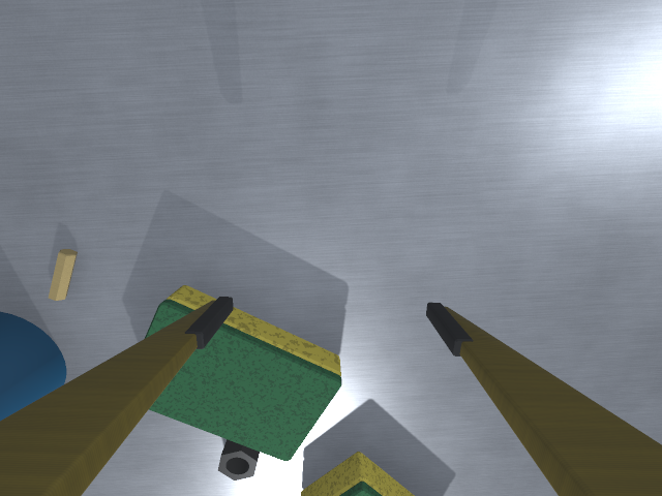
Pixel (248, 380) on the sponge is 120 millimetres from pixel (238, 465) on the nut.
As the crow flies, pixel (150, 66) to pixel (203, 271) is 137 millimetres.
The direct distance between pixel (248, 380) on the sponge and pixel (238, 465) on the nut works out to 120 millimetres.
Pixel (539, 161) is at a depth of 188 millimetres.
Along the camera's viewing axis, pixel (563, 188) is 194 millimetres out.
